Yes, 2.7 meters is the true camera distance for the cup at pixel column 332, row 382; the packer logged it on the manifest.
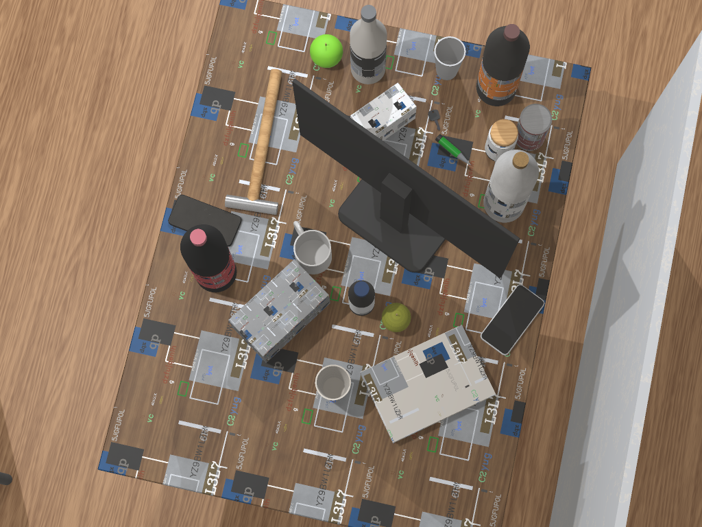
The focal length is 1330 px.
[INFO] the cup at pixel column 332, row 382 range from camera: 2.7 meters
